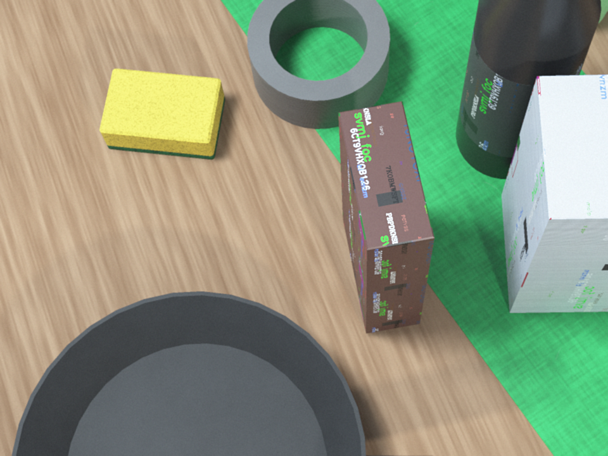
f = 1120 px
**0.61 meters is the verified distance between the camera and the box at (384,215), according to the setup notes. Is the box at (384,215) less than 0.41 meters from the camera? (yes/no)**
no

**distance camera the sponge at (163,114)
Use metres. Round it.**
about 0.79 meters

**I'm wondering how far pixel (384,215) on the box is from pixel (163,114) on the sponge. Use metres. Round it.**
about 0.24 meters

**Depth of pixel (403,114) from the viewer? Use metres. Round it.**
about 0.63 meters

